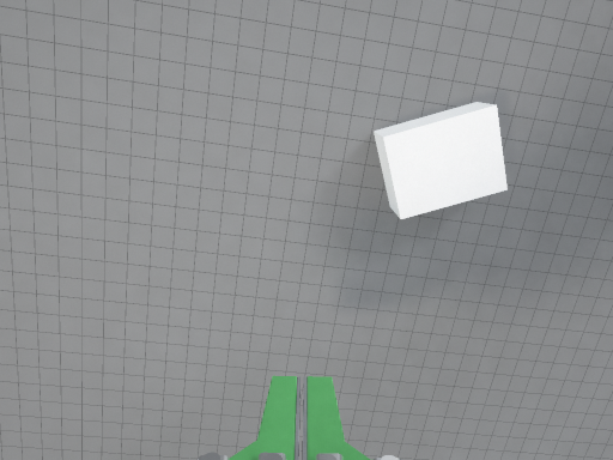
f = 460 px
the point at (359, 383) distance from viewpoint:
8.4 inches
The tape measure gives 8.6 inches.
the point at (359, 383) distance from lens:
8.6 inches
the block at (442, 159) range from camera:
6.6 inches
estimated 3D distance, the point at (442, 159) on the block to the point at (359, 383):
4.5 inches
